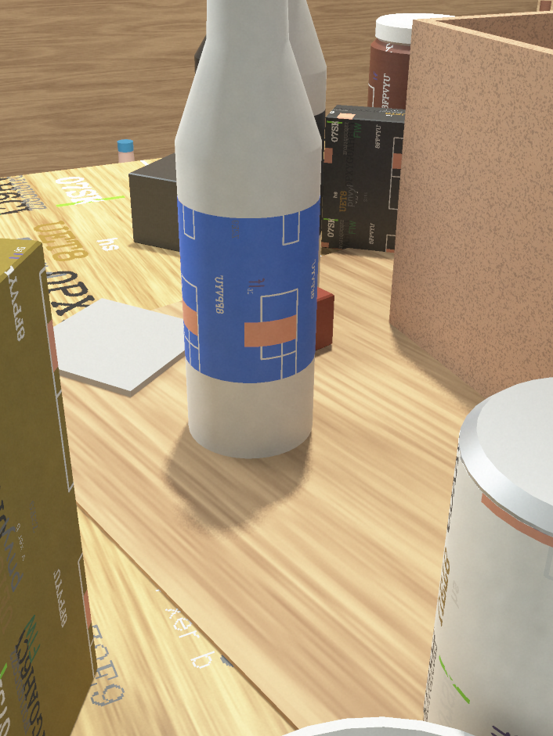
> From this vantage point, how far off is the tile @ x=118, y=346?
0.484 meters.
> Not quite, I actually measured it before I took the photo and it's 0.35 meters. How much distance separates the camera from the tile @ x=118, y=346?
0.35 meters.
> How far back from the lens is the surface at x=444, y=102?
0.308 meters.
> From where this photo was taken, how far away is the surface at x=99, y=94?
2.012 meters.
